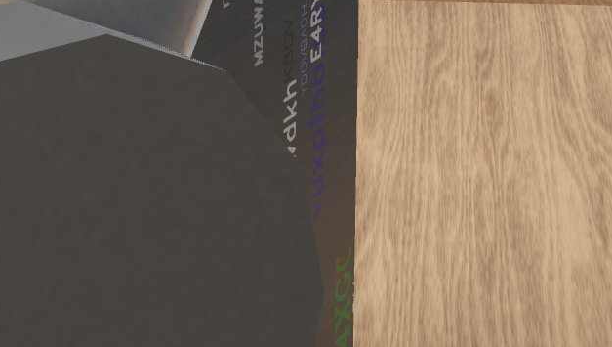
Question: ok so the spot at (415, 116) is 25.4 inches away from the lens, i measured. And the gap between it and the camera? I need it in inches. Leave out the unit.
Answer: 25.4

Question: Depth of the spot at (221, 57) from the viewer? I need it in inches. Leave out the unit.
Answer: 15.1

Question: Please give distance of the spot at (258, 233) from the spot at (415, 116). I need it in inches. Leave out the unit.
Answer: 16.8

